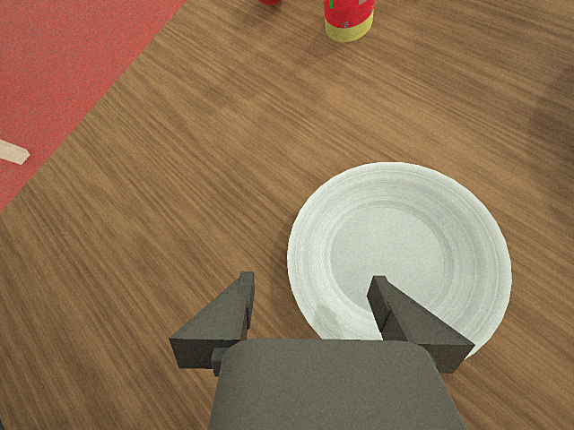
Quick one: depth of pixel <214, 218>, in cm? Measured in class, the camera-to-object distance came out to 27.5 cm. 27.5 cm
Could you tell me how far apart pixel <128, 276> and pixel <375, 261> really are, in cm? 27.9 cm
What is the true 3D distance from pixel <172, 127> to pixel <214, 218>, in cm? 14.5 cm
